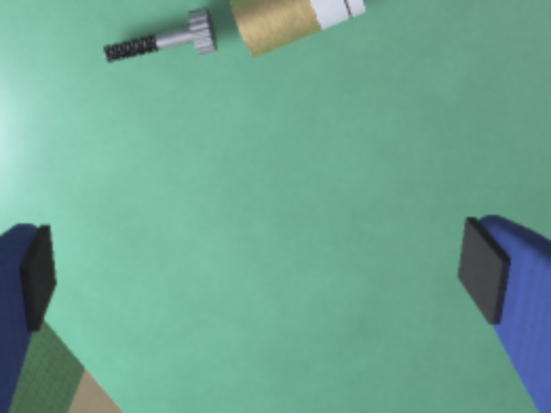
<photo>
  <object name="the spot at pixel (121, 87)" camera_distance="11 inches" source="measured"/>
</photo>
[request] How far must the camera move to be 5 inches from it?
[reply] 6 inches
